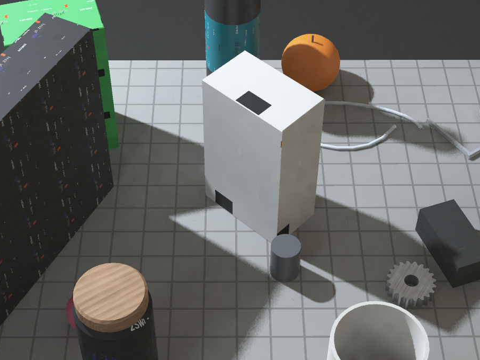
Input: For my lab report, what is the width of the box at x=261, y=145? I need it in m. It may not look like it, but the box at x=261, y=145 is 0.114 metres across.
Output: 0.114
